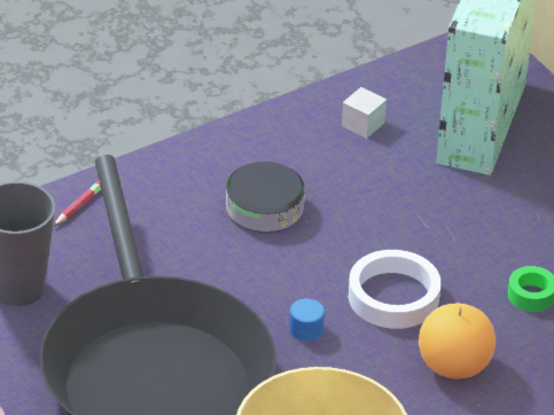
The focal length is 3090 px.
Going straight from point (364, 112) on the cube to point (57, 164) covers 1.41m.
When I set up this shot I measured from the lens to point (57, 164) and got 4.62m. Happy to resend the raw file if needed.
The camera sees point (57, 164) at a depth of 4.62m.
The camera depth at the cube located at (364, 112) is 3.33m.
